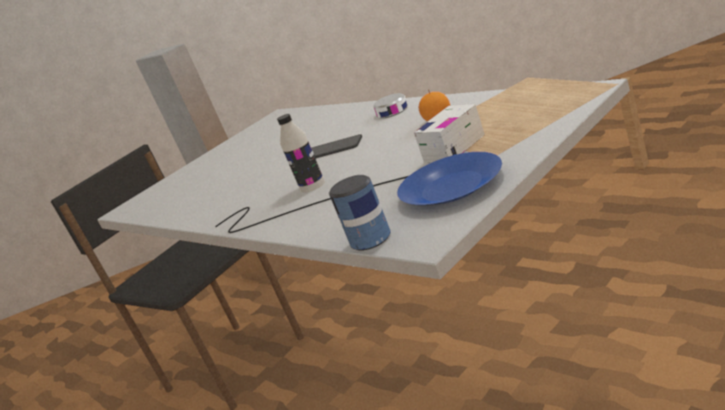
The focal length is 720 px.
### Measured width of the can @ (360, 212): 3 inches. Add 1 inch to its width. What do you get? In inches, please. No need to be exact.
4 inches

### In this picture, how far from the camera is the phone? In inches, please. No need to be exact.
~72 inches

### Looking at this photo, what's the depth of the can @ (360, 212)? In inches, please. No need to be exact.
~49 inches

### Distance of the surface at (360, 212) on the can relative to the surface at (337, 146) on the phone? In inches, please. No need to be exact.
~24 inches

